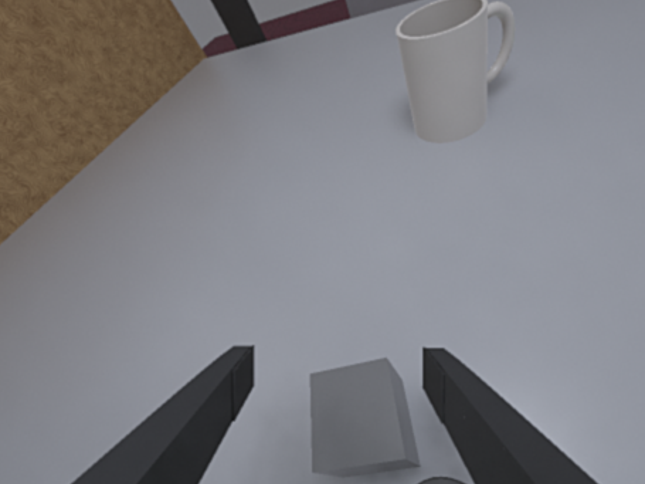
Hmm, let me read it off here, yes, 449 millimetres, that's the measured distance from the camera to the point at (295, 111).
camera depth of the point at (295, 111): 449 millimetres.
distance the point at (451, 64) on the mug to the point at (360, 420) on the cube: 251 millimetres.
